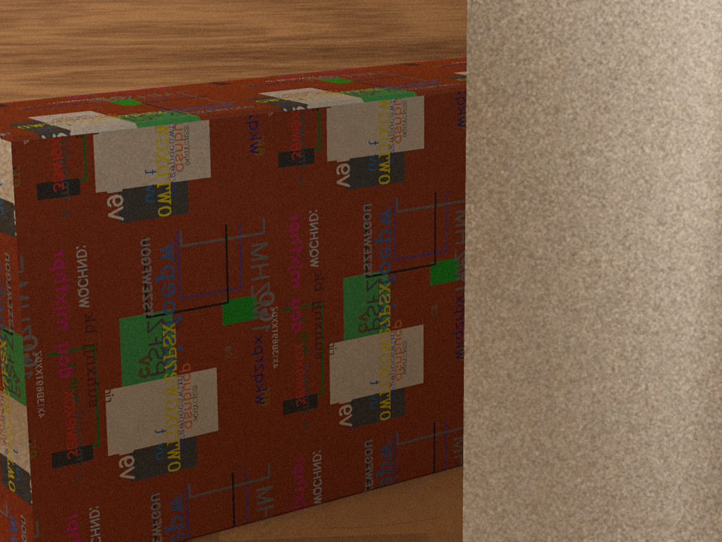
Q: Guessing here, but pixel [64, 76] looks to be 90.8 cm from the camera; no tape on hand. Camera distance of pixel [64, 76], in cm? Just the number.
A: 63.1
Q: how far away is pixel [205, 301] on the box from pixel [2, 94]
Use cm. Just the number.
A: 32.8
